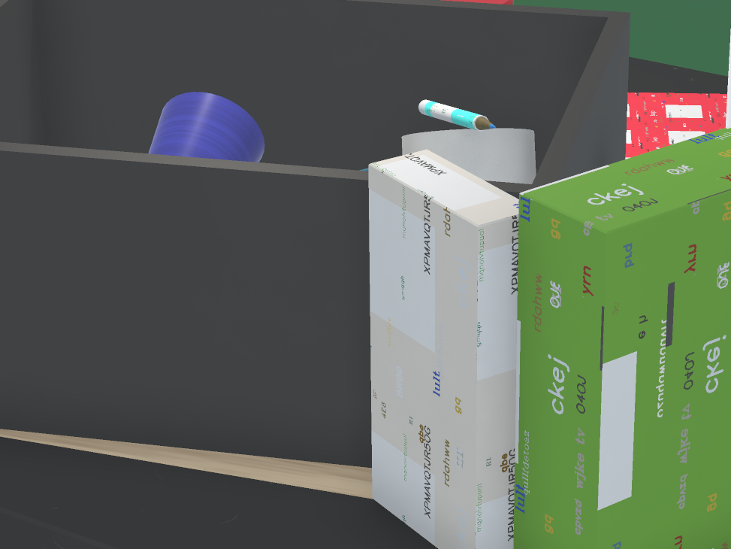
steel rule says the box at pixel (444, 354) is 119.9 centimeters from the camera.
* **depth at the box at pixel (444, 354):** 119.9 centimeters.
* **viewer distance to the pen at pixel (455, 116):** 146.3 centimeters.
